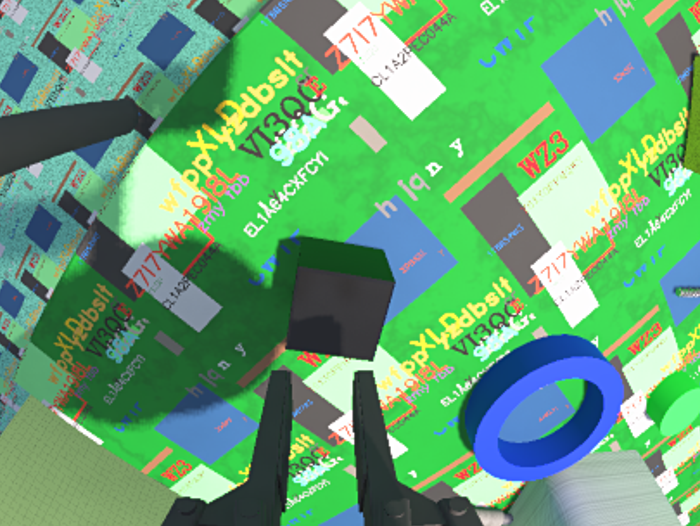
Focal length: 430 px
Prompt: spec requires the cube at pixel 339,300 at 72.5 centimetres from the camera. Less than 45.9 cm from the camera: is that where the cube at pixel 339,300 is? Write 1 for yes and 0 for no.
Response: 1

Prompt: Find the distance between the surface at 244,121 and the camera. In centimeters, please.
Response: 18.1 cm

